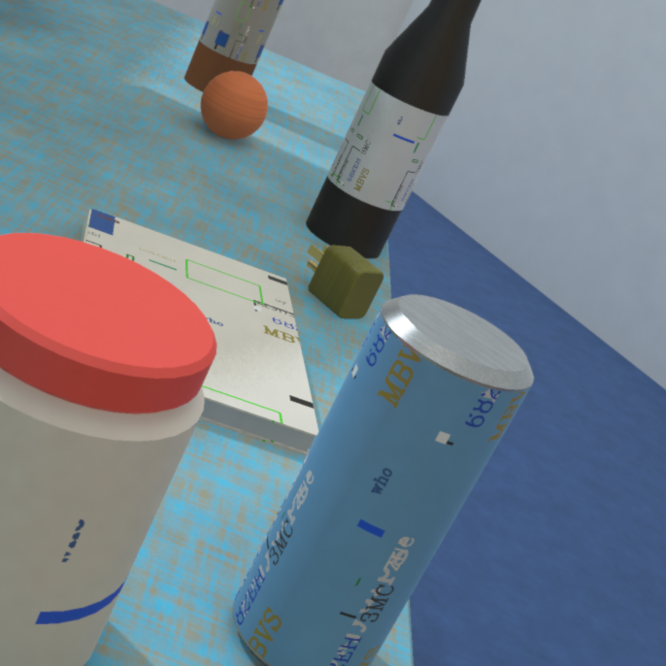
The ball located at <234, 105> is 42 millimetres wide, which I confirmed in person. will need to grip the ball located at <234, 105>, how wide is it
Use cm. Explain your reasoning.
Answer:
True size ≈ 4.2 cm, as given
So the width is 4.2 cm.
